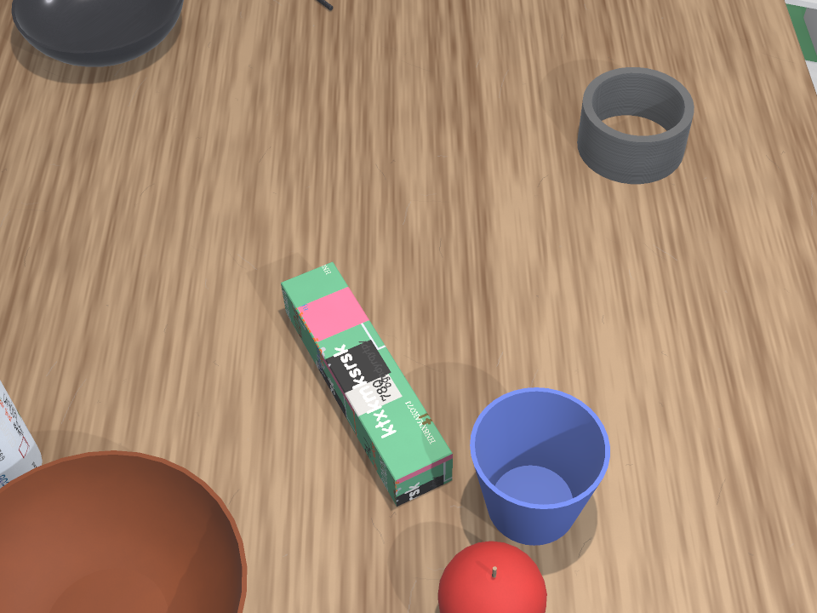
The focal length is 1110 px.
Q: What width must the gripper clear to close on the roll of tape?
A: For the roll of tape, the width is 8.7cm.
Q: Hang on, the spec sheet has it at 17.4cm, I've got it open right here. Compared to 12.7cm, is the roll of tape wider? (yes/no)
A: Yes
